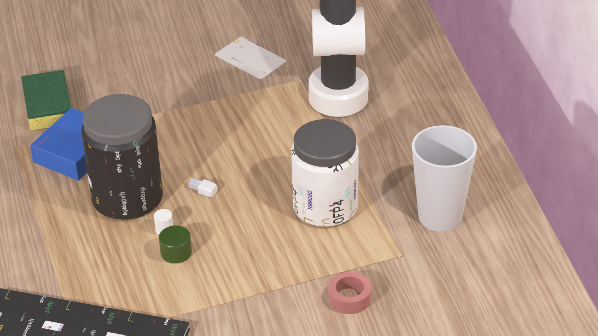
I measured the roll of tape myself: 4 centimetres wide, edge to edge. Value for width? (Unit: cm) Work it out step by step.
Actual size = 4.0 cm (as stated)
No estimate is needed, so the answer is 4.0 cm.
